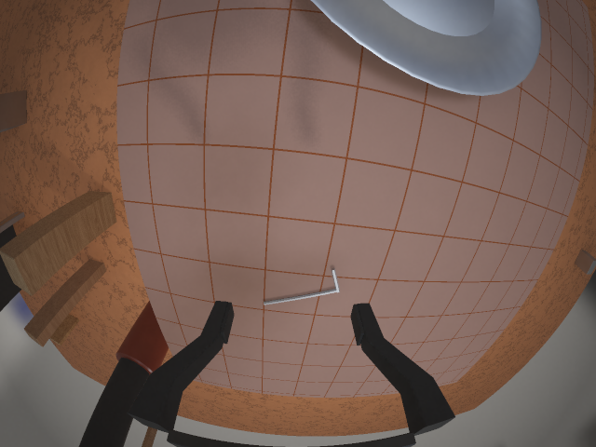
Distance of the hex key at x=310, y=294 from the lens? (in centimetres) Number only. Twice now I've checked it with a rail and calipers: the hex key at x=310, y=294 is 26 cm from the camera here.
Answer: 26
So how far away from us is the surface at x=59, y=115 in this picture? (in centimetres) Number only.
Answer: 100.4
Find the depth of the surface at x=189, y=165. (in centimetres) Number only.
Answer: 20.1
